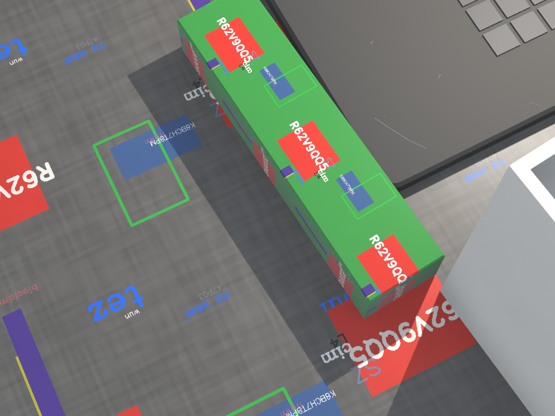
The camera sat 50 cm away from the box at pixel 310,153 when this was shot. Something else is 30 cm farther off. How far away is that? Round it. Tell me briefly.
Going by the figure you gave, it's 80 cm.
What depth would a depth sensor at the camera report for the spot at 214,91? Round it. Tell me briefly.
Depth: 54 cm.
